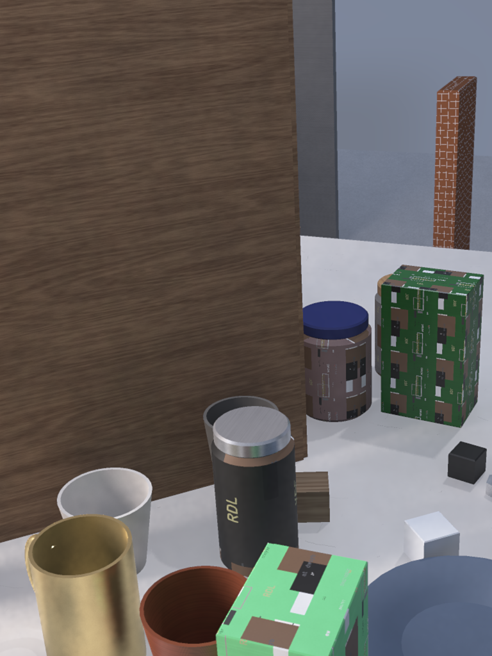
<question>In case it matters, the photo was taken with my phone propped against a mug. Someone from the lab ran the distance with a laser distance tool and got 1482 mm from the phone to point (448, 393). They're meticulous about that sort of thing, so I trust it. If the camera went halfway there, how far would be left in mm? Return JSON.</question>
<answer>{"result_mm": 741}</answer>
